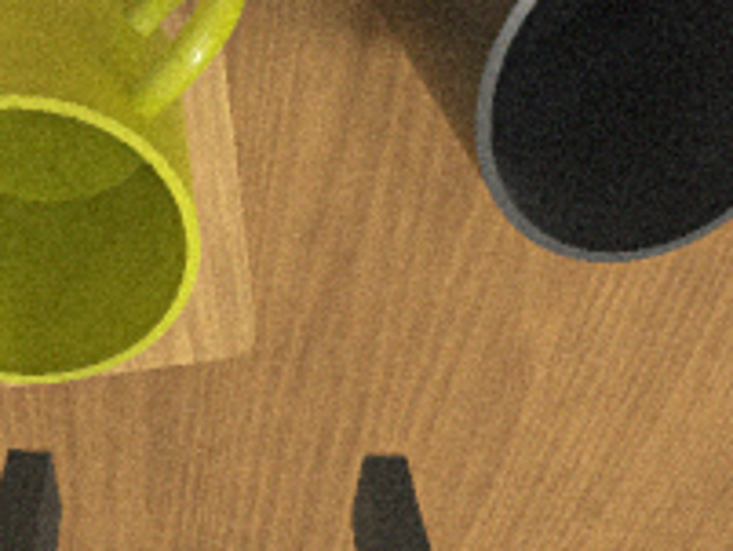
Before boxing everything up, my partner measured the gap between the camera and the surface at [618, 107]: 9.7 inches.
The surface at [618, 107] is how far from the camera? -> 9.7 inches
